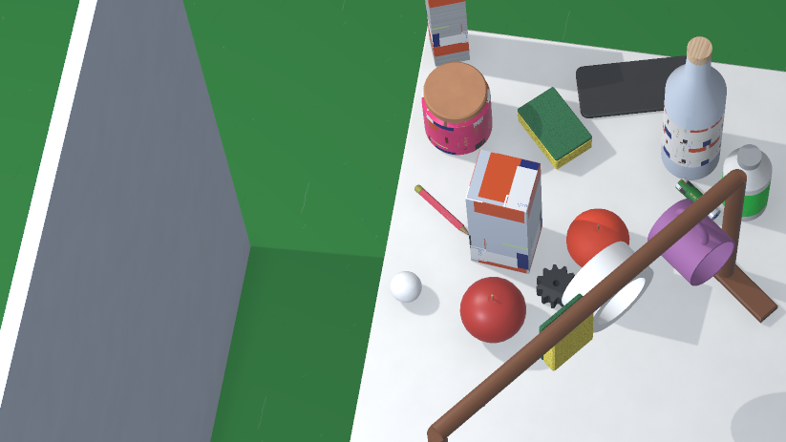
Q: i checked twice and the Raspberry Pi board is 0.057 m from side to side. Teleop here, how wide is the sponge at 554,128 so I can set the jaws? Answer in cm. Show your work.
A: Distance ≈ 362.2 cm
Opposite edges: (535, 142), (573, 113)
Apparent size = √((573 − 535)² + (142 − 113)²) = 48 px
Focal length ≈ 2830 px
Physical size = distance × apparent size ÷ focal length = 362.2 × 48 ÷ 2830 = 6.1 cm
